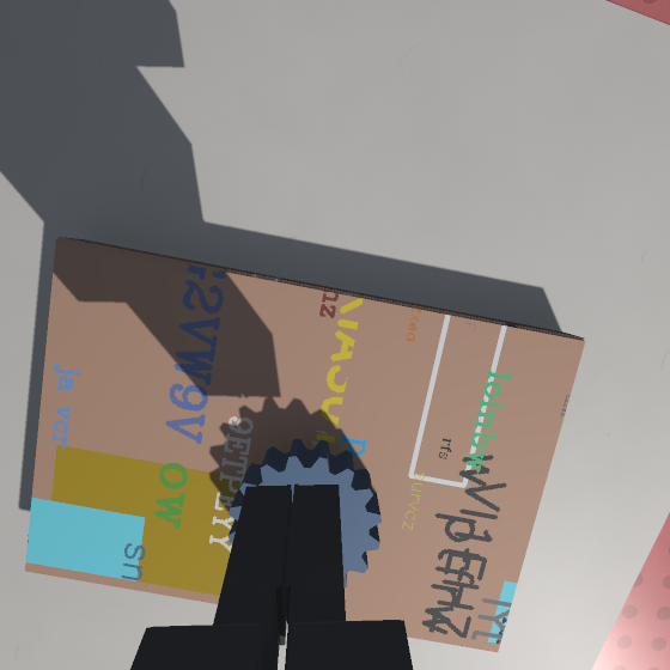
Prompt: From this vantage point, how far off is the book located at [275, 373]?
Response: Roughly 16.5 centimetres.

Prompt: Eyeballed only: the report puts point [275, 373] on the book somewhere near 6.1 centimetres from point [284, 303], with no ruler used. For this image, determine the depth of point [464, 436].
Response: Roughly 16.8 centimetres.

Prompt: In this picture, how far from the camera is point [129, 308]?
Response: Roughly 16.1 centimetres.

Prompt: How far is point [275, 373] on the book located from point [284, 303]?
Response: Roughly 2.6 centimetres.

